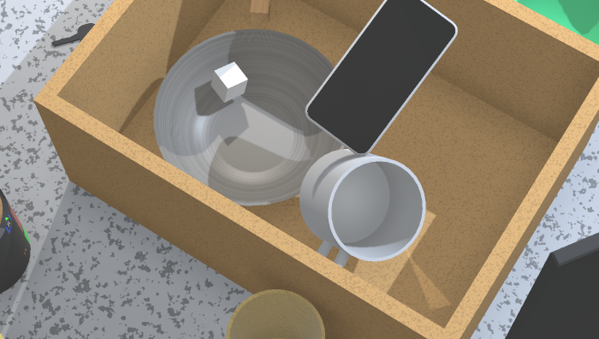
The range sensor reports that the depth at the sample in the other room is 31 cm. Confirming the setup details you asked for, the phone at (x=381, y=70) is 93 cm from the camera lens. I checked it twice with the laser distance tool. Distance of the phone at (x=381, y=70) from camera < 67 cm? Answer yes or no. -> no
